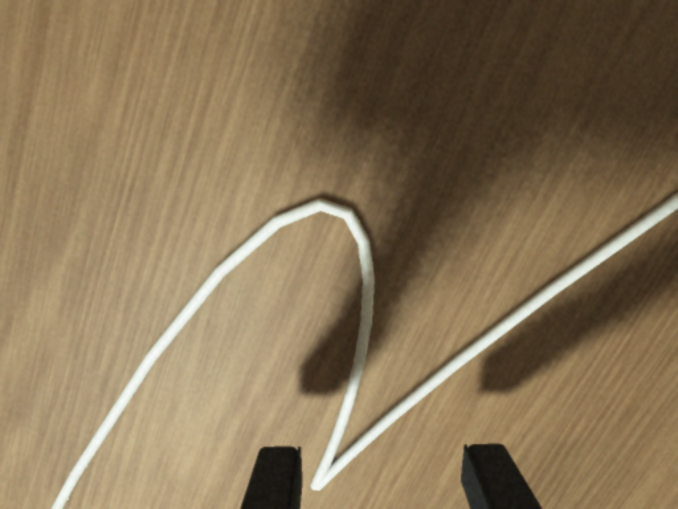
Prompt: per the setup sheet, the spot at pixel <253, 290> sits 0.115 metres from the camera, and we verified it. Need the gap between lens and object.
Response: 0.115 metres

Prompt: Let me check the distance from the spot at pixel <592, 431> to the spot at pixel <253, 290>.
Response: 0.111 metres

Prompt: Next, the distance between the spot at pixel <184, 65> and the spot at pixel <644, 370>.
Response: 0.15 metres

